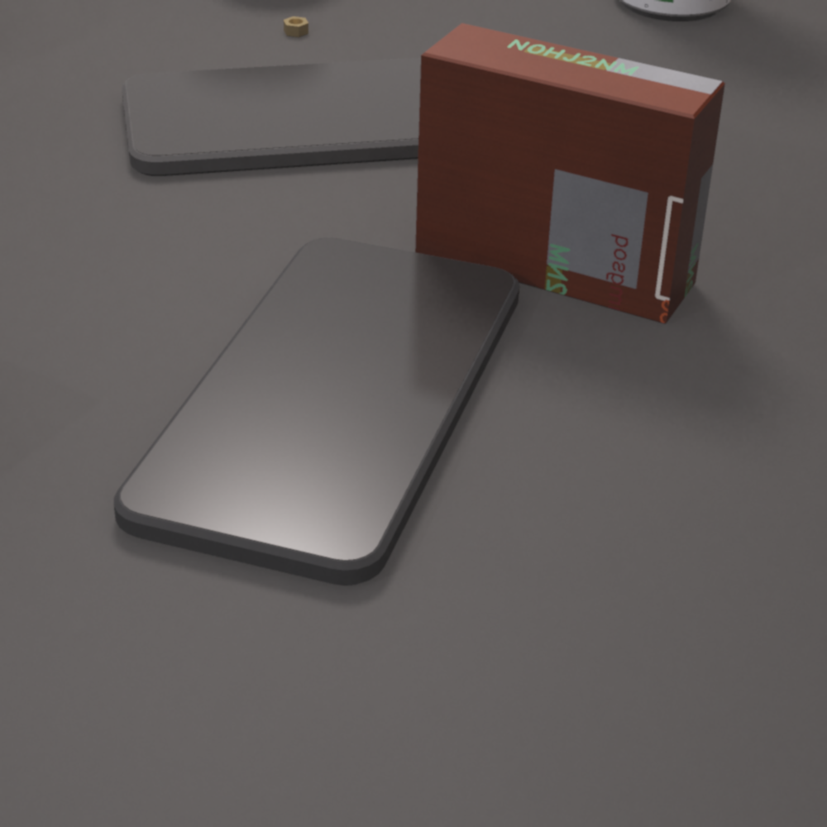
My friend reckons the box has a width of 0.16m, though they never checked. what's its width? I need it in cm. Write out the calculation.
Distance ~ 51.6 cm
Endpoints: (419, 141), (706, 205)
Apparent size = sqrt((706 - 419)**2 + (205 - 141)**2) = 294 px
Focal length ~ 1620 px
Actual size = distance * apparent size / focal length = 51.6 * 294 / 1620 = 9.4 cm
